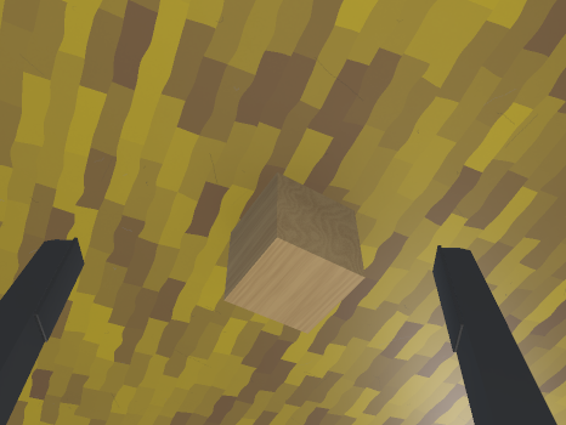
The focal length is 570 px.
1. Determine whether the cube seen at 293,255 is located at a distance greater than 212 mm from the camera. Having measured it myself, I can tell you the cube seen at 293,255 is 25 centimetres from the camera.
Yes.
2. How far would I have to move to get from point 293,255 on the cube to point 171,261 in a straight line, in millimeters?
96 mm.
